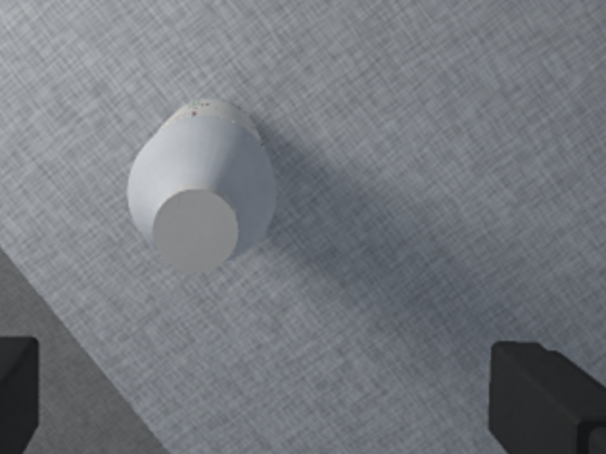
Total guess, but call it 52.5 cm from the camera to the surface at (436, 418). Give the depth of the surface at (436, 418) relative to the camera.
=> 50.6 cm
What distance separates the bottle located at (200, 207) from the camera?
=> 23.2 cm
